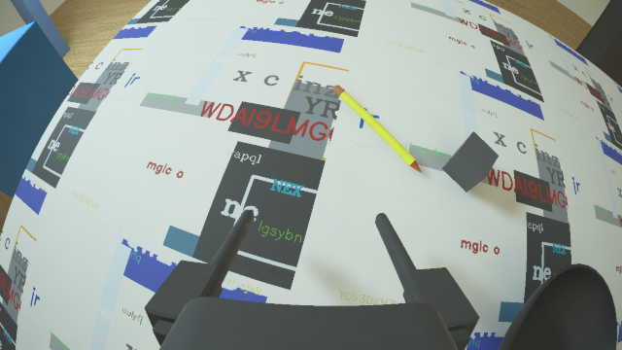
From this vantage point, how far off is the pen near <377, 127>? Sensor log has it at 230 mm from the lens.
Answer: 230 mm
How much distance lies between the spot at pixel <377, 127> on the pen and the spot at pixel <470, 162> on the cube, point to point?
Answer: roughly 87 mm
